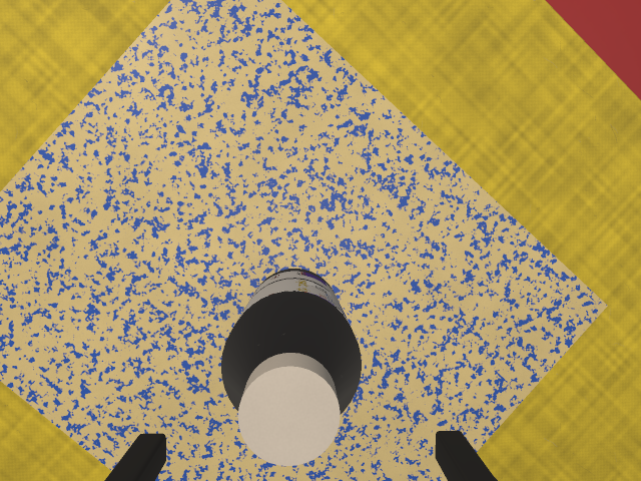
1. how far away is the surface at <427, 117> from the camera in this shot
27 centimetres
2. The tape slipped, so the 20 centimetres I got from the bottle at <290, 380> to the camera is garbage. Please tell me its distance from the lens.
12.7 centimetres
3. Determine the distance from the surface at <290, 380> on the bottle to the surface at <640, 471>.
29.7 centimetres
